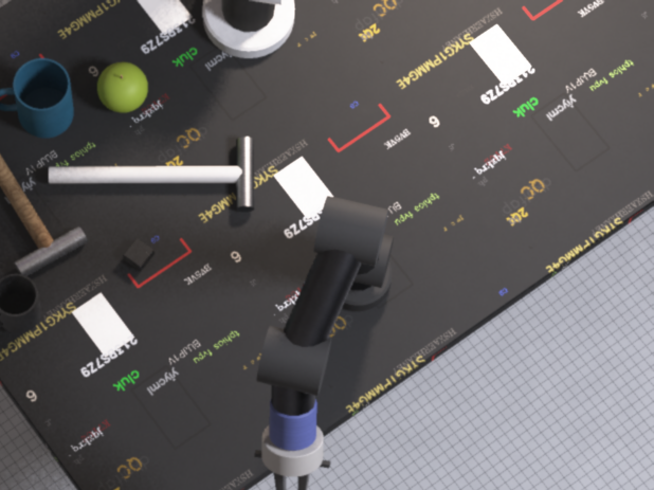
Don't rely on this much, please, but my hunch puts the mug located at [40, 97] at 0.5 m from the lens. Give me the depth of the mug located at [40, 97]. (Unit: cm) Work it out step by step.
Real size ≈ 10.6 cm
Opposite edges: (15, 76), (71, 119)
Size in the image = √((71 - 15)² + (119 - 76)²) = 71 px
Focal length ≈ 3110 px
Depth = focal length · real size / size in the image = 3110 · 10.6 / 71 = 464.3 cm
